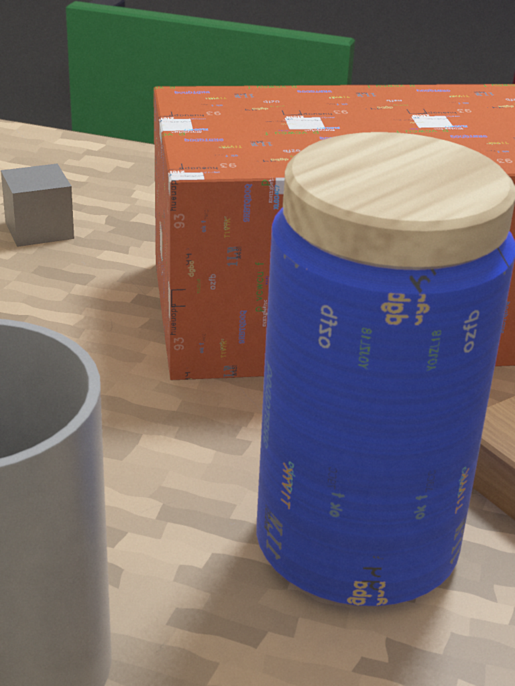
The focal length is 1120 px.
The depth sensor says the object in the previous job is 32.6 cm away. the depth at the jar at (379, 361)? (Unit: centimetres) The camera is separated from the jar at (379, 361) by 32 cm.
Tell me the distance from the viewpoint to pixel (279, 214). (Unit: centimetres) Measured from the camera, pixel (279, 214) is 34.4 cm away.
